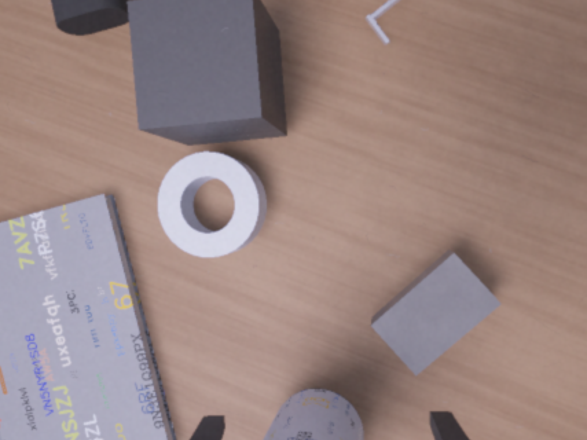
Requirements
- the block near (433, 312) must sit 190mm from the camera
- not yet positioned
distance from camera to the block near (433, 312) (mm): 253
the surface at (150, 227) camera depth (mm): 305
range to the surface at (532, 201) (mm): 263
